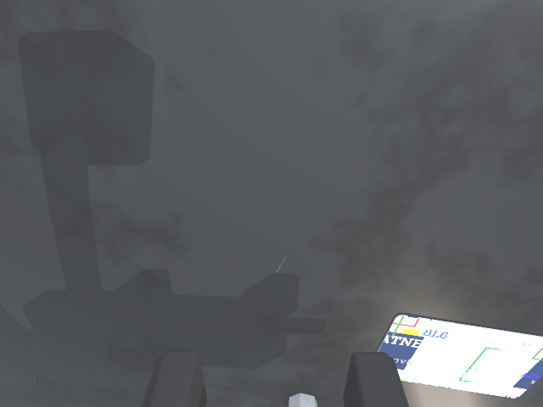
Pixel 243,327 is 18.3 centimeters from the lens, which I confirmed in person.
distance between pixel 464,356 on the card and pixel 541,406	7.1 centimeters
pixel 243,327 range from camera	18.3 centimeters
